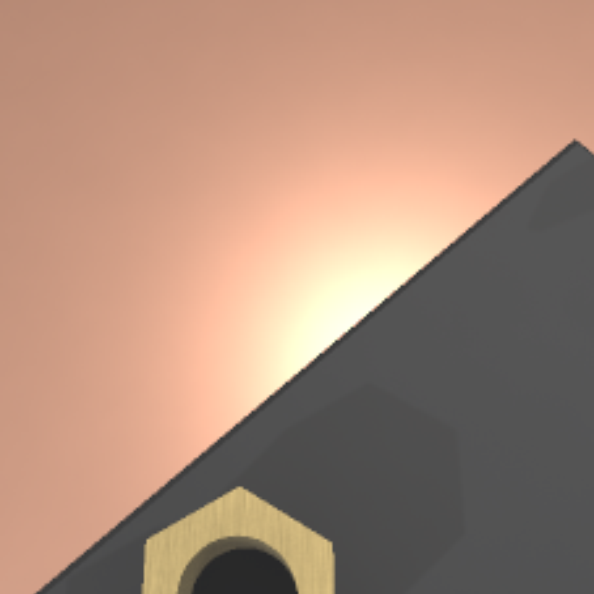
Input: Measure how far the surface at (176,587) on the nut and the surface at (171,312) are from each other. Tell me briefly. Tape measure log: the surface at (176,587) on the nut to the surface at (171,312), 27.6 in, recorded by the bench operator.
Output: Straight line: 27.6 in.
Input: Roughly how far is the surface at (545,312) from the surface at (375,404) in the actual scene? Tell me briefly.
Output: 1.9 in
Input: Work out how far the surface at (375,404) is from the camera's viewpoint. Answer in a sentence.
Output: It's 8.7 in away.
